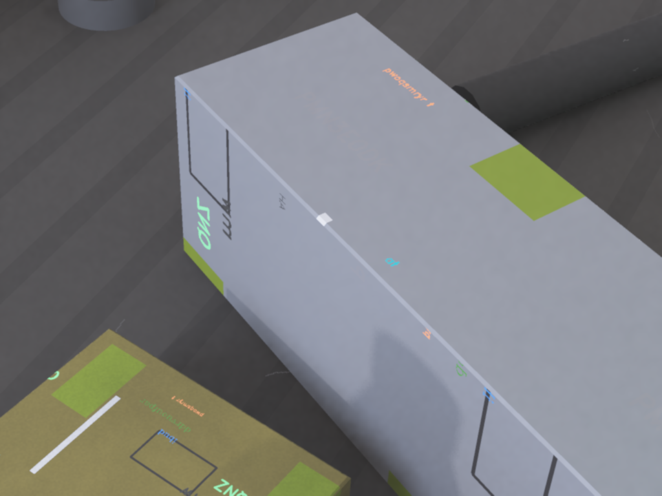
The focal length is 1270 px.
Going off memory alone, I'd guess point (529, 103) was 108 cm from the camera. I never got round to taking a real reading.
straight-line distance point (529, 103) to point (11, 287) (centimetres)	20.6
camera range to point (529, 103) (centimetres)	49.2
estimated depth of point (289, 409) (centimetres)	40.1
